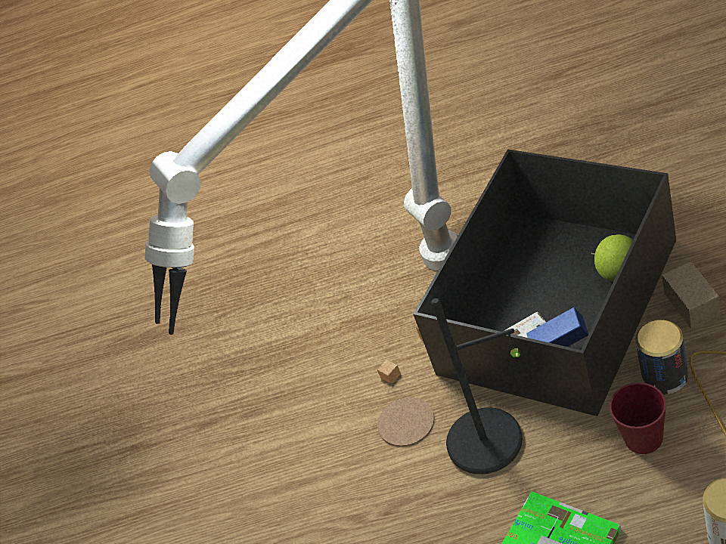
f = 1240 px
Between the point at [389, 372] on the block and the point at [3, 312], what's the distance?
0.9 m
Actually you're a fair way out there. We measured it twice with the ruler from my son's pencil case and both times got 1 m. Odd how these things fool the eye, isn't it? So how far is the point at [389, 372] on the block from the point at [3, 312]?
1 m
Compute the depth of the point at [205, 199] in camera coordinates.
2.9 m
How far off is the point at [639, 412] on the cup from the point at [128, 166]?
1.5 m
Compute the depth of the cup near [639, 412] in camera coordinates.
2.2 m
